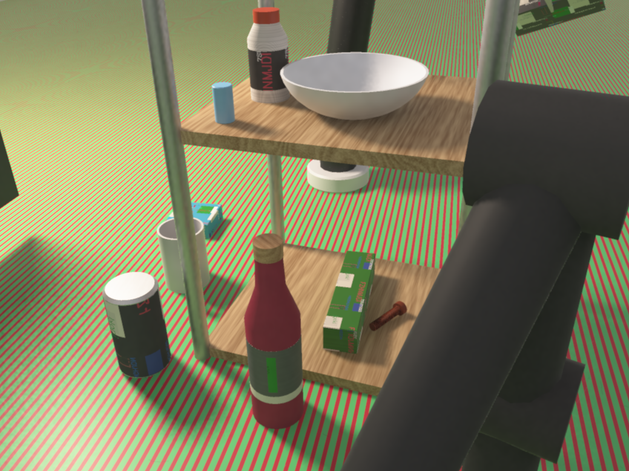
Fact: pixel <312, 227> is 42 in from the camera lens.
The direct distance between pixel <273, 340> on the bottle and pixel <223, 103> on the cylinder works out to 10 in.
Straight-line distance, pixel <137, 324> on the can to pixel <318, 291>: 11 in.
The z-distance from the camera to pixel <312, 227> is 42 in.
